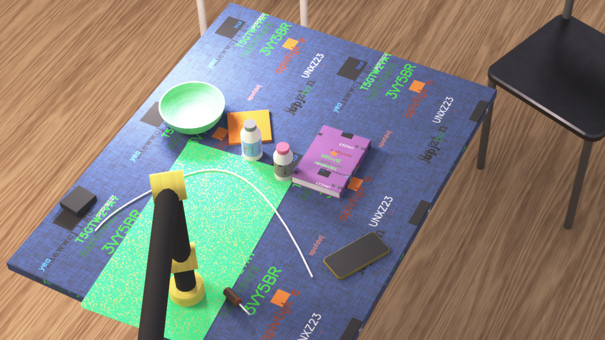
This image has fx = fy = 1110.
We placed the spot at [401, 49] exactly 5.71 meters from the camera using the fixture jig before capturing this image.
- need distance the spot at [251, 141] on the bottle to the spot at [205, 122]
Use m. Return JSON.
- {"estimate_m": 0.25}
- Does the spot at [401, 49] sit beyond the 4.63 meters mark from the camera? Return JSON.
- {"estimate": true}
